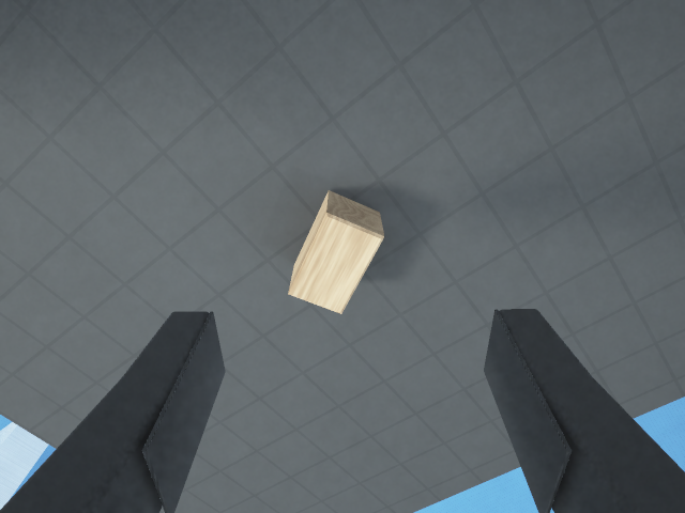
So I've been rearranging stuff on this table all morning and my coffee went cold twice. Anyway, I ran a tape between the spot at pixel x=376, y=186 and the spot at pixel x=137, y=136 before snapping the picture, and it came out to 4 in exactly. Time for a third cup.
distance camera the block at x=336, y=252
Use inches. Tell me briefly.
The depth is 6.6 in.

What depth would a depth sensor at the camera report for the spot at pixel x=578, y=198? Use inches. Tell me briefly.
7.4 in.

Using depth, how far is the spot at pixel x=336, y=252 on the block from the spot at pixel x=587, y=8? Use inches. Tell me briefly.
It comes to 5 in.

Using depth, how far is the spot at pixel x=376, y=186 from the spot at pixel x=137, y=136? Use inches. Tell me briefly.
It comes to 4 in.

